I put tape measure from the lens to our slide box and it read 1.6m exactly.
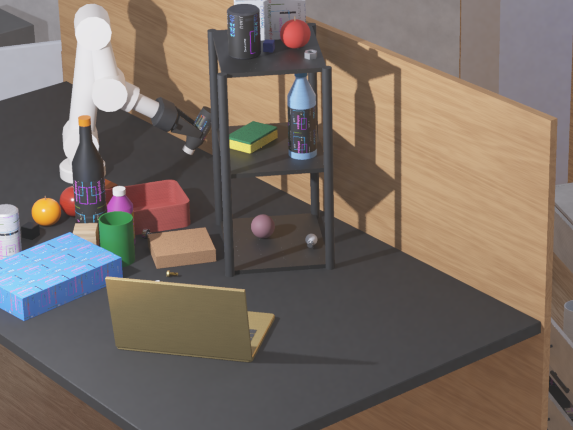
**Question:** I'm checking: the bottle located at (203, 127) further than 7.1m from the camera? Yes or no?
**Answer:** No.

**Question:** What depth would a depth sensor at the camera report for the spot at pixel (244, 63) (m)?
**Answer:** Approximately 4.8m.

